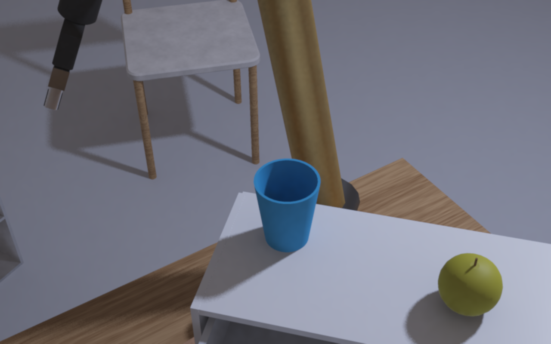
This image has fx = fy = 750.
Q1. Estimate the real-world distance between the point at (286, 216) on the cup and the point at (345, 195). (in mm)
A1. The Euclidean distance from the point at (286, 216) on the cup to the point at (345, 195) measures 542 mm.

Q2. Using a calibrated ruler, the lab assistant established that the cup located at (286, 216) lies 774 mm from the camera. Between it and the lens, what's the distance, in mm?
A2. Relative to the camera, the cup located at (286, 216) sits at a depth of 774 mm.

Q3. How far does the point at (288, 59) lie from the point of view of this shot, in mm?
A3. The camera is separated from the point at (288, 59) by 1059 mm.

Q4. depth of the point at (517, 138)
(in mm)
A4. Seen from the camera, the point at (517, 138) lies at a depth of 2711 mm.

